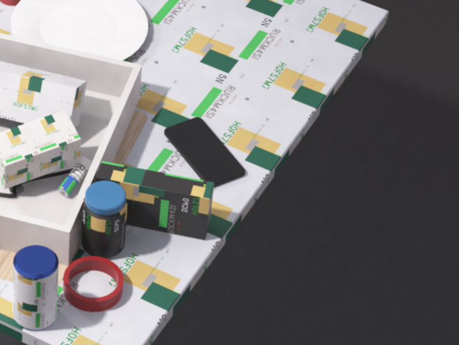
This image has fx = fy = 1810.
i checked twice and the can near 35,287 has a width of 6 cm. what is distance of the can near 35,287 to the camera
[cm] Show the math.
Actual size = 6.0 cm (your figure)
Edge pixels: (13, 287), (57, 287)
Size in pixels = 57 - 13 = 44 px
Depth = focal length × actual size / size in pixels = 1810 × 6.0 / 44 = 246.8 cm
